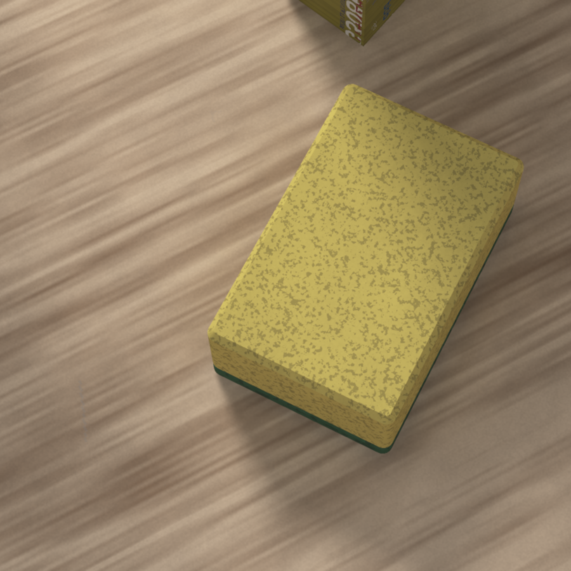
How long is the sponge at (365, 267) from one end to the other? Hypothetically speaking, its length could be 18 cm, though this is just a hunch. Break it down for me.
Depth: about 53.5 cm
Endpoints: (289, 409), (436, 121)
Size in pixels = sqrt((436 - 289)^2 + (409 - 121)^2) = 323 px
Focal length: about 1700 px
Actual size = depth * size in pixels / focal length = 53.5 * 323 / 1700 = 10.2 cm
